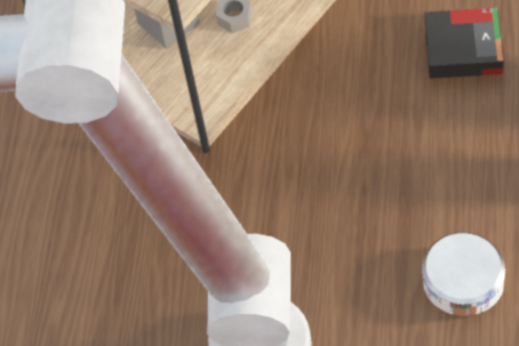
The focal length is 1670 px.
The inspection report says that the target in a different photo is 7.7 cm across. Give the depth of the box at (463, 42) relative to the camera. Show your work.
Physical size ≈ 8.5 cm
Endpoints: (426, 45), (501, 40)
Apparent size = √((501 - 426)² + (45 - 40)²) = 75 px
Distance from the camera = focal length · physical size / apparent size = 1670 · 8.5 / 75 = 189.3 cm
